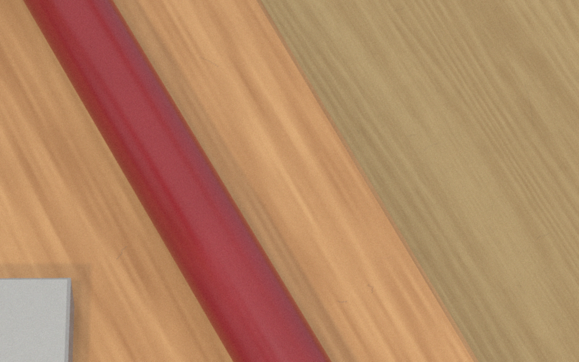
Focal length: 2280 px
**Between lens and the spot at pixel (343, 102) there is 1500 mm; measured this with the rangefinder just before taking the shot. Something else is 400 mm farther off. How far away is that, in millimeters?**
1900 mm

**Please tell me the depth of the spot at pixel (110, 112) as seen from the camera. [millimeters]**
Approx. 613 mm

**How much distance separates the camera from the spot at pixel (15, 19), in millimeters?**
Approx. 651 mm

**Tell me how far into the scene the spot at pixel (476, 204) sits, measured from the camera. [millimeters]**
Approx. 1463 mm

